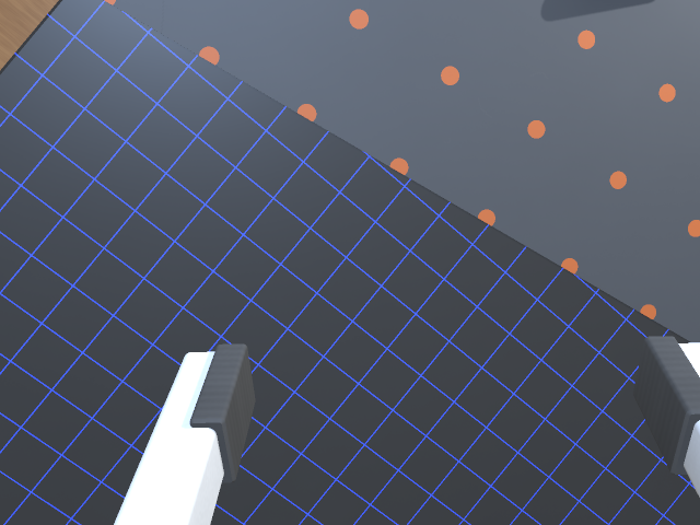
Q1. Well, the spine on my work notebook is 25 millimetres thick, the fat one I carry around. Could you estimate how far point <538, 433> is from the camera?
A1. It's about 343 millimetres away.

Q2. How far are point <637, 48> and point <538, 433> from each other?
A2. Roughly 201 millimetres.

